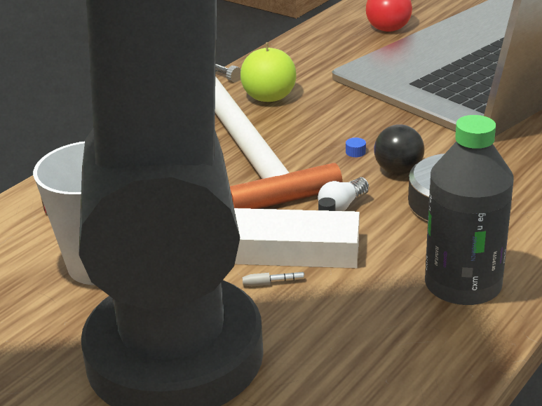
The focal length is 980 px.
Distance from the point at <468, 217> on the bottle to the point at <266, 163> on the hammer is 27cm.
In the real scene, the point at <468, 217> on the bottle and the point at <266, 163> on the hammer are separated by 27cm, point to point.
